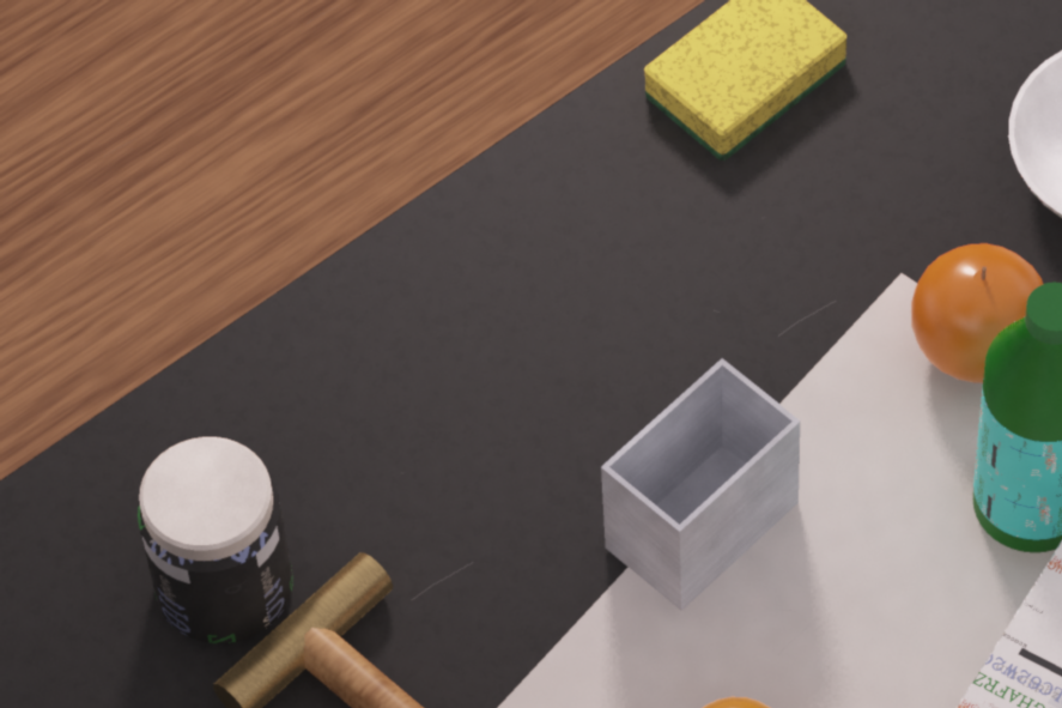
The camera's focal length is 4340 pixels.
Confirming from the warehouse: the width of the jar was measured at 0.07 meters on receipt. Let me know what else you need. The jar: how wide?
0.07 meters.

